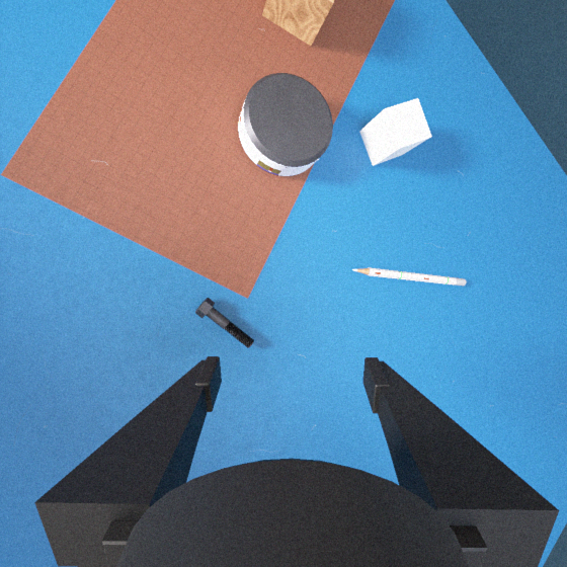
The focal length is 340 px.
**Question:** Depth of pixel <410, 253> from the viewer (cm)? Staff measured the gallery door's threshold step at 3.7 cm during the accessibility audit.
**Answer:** The camera is 37.6 cm from pixel <410, 253>.

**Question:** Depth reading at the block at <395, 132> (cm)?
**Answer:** I'd say 32 cm.

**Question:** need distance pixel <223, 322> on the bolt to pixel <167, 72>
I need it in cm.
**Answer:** About 23.1 cm, straight-line.

